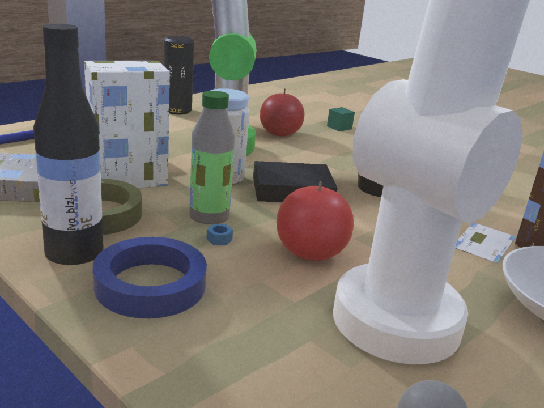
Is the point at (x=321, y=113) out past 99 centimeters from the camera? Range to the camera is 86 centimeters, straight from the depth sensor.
no
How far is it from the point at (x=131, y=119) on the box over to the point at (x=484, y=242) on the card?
It comes to 34 centimeters.
